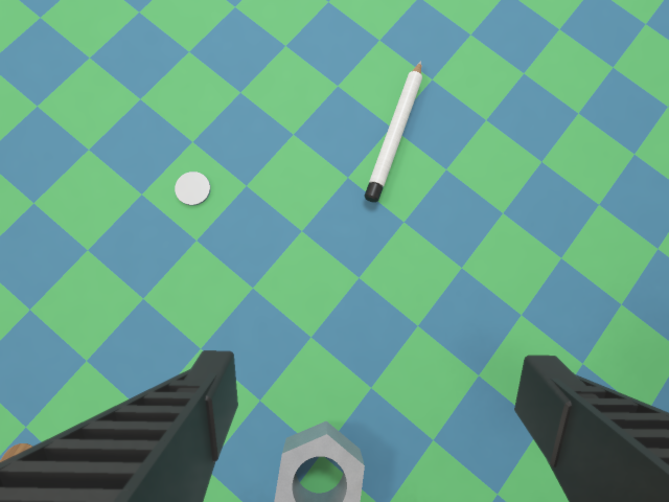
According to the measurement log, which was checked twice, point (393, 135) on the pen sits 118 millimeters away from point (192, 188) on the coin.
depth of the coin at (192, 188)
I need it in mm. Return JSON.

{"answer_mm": 200}

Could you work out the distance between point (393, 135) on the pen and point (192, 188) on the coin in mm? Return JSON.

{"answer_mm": 118}

